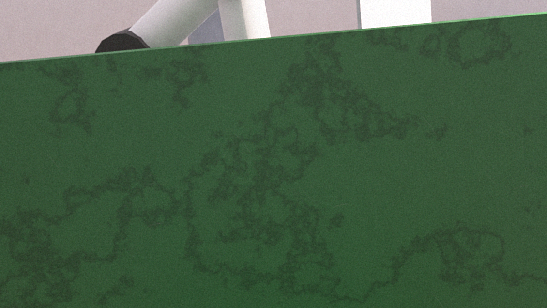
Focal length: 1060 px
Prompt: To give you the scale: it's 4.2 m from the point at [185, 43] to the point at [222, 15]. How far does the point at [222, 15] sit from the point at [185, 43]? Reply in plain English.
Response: 4.2 m

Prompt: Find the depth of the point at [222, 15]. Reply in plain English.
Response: Depth: 2.01 m.

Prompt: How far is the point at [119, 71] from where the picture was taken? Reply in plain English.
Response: Depth: 1.59 m.

